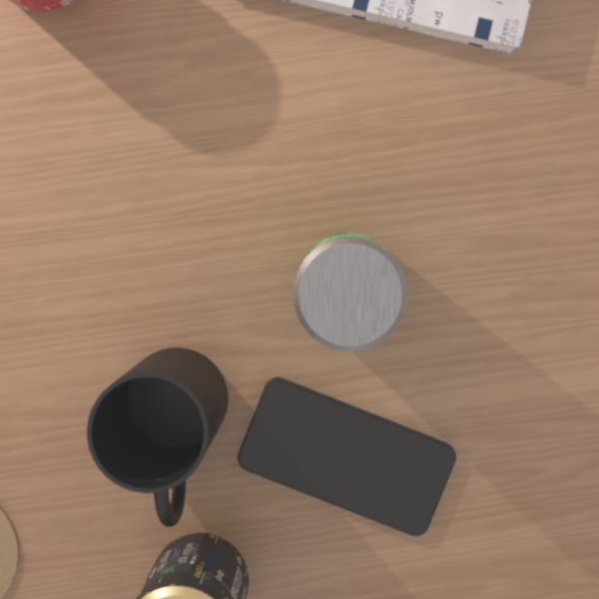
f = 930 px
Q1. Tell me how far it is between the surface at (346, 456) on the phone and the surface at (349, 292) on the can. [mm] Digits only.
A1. 167

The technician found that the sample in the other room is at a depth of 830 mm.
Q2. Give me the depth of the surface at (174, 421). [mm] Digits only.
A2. 716

